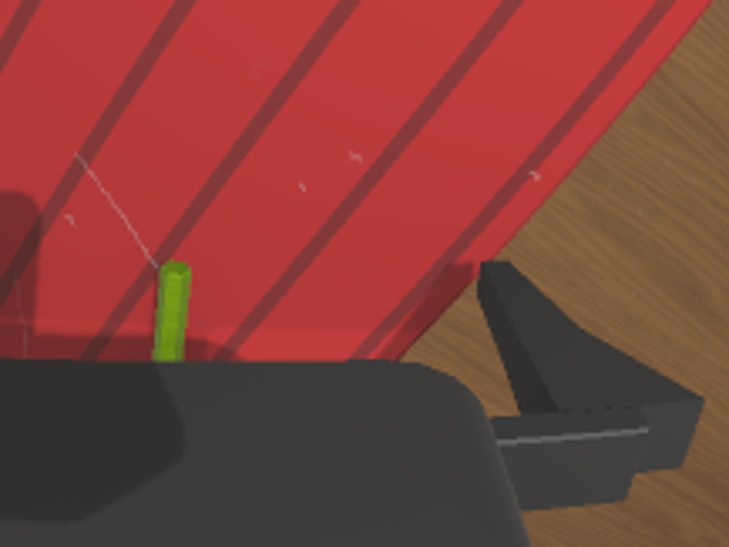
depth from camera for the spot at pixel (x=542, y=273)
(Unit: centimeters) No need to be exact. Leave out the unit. 124
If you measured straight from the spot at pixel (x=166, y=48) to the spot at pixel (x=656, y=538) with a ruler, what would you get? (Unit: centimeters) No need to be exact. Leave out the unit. 165
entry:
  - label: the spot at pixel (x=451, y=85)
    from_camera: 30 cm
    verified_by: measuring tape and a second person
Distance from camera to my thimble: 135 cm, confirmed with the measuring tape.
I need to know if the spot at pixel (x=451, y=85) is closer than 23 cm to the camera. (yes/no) No.
